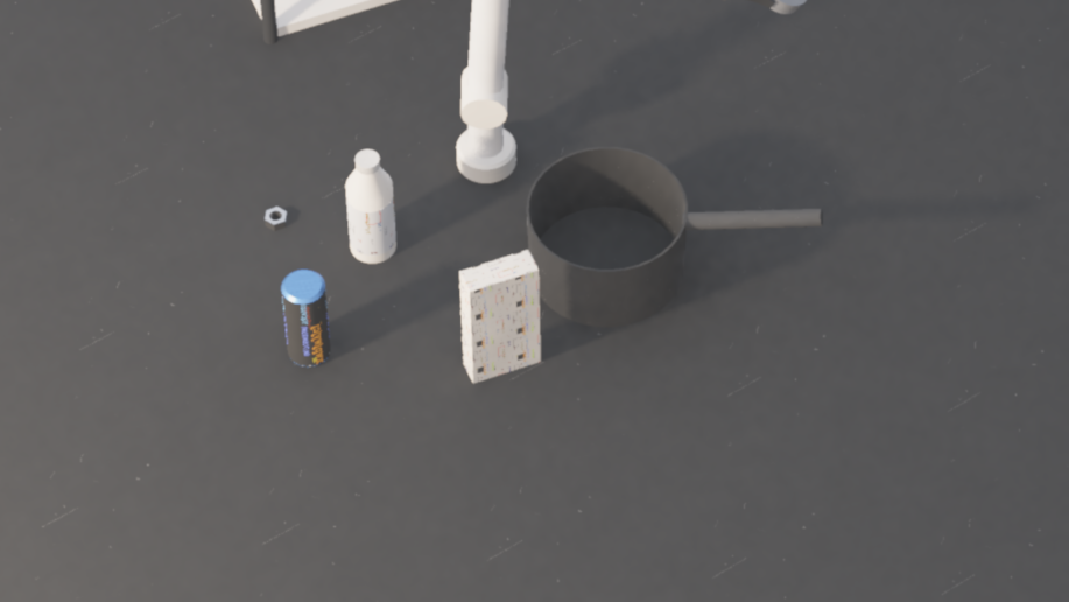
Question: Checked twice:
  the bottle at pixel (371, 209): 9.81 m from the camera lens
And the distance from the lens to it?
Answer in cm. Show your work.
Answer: Distance ~ 981.0 cm (from the question)
No estimate is needed, so the answer is 981.0 cm.
